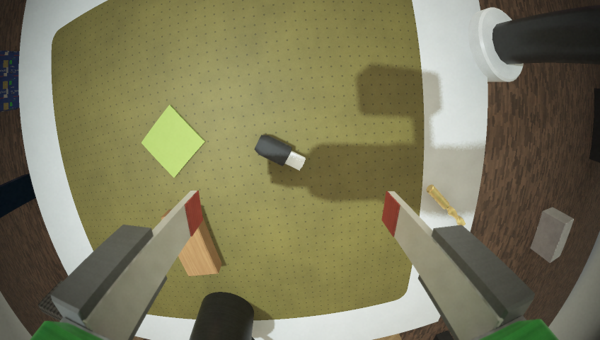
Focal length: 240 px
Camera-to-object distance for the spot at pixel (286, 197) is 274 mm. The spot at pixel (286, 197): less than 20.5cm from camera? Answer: no
